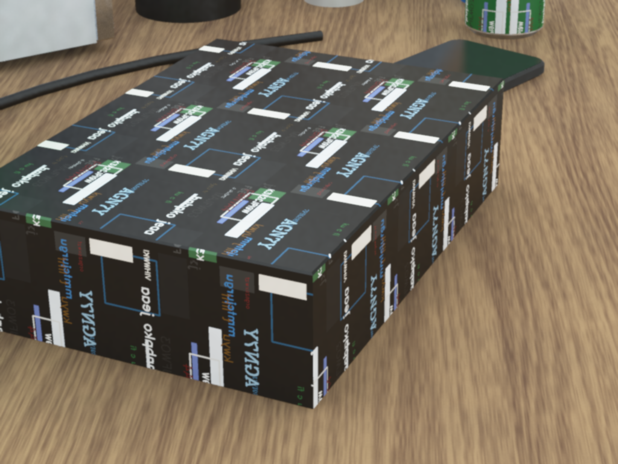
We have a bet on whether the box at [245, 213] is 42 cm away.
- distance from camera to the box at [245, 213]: 52 cm.
